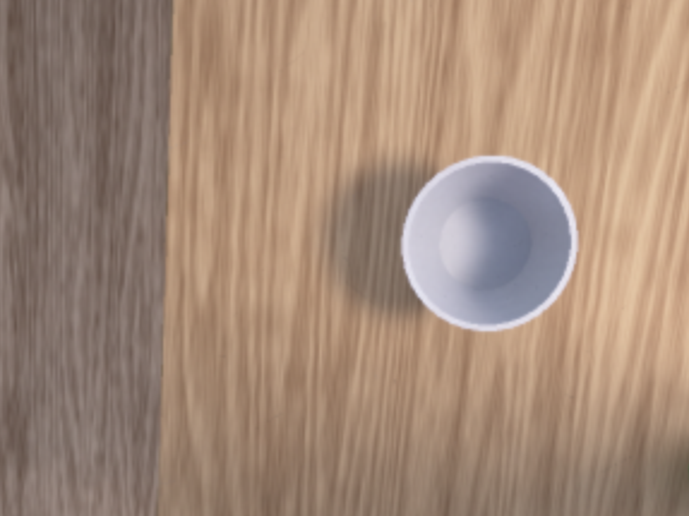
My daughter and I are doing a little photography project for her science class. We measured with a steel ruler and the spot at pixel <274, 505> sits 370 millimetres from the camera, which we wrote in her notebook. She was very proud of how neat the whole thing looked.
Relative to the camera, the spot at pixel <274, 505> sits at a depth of 370 millimetres.
